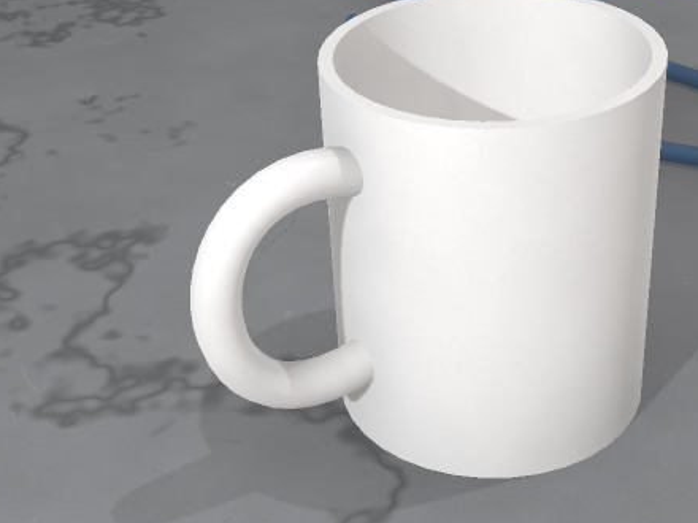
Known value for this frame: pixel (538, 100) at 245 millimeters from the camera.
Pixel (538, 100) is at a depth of 245 millimeters.
